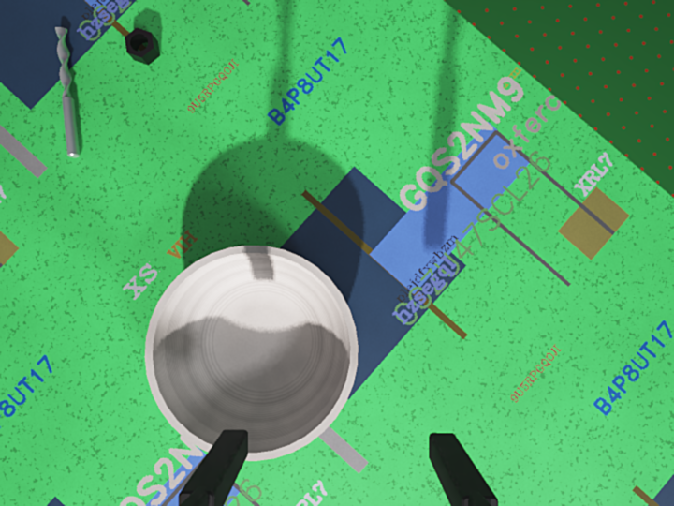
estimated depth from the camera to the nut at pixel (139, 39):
177 mm
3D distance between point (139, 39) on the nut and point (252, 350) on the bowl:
157 mm
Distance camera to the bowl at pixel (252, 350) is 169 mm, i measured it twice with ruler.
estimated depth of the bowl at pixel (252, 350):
169 mm
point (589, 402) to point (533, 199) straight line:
98 mm
